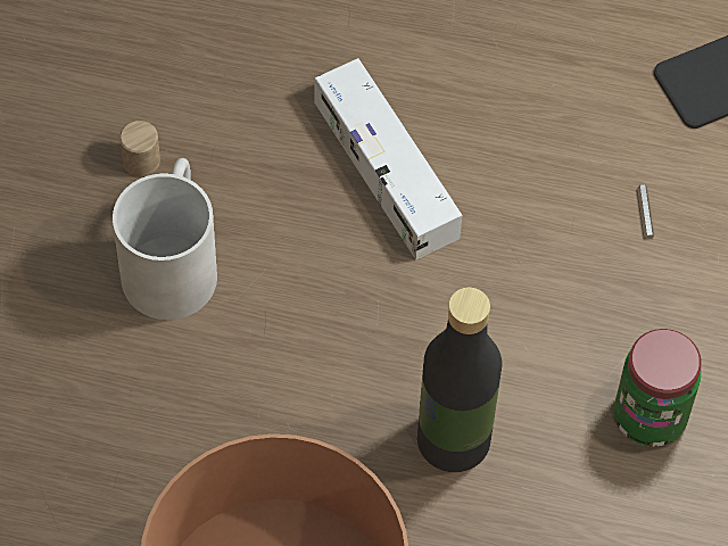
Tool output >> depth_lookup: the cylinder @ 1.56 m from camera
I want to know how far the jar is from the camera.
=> approx. 1.44 m
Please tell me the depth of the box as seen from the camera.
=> approx. 1.56 m
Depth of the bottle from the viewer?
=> approx. 1.4 m
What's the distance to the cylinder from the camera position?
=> 1.56 m
